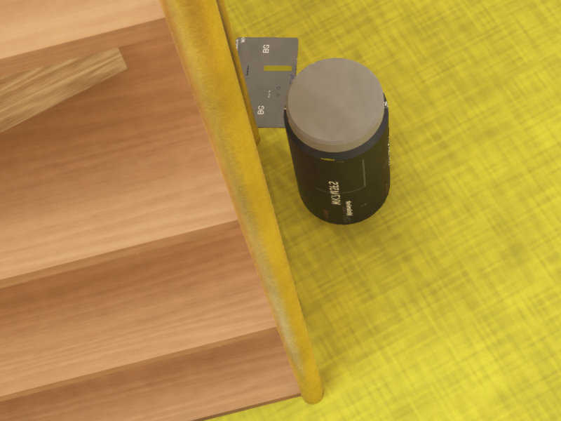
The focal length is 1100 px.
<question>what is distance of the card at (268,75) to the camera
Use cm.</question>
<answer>about 92.6cm</answer>
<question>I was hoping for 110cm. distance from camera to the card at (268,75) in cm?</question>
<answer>about 92.6cm</answer>
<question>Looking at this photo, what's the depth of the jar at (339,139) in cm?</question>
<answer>about 73.7cm</answer>
